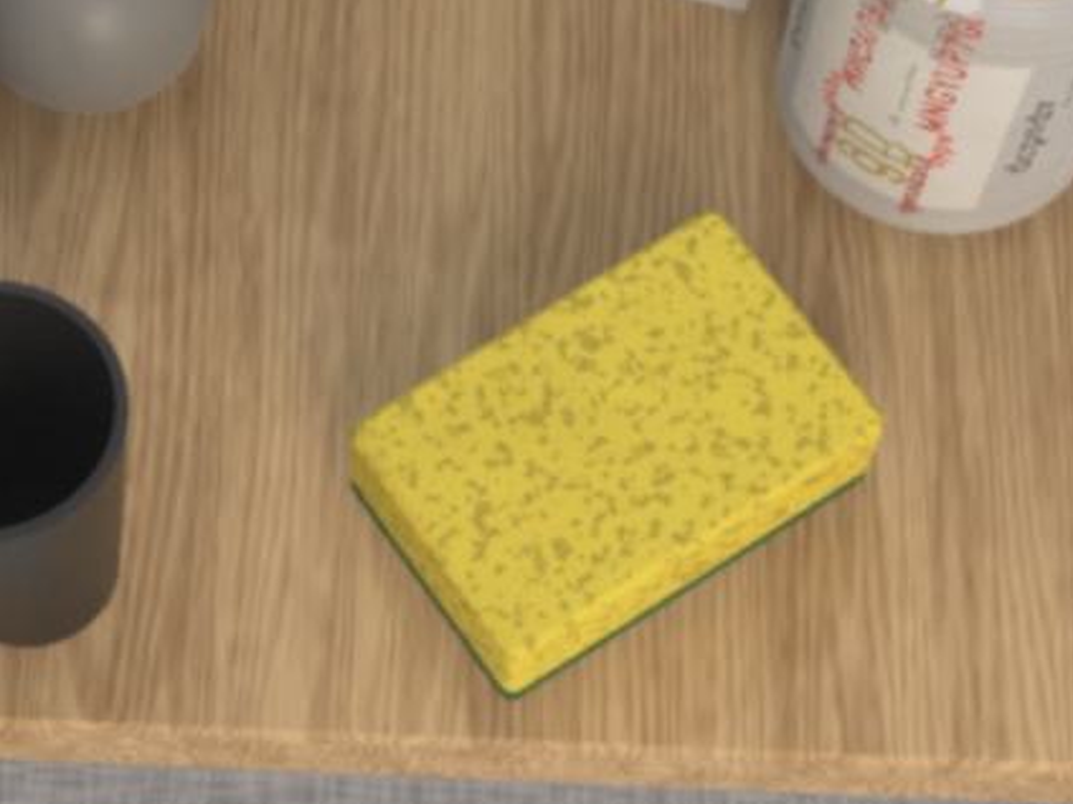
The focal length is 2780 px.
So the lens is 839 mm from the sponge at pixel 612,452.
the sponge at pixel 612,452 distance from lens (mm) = 839
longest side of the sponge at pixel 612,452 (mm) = 143
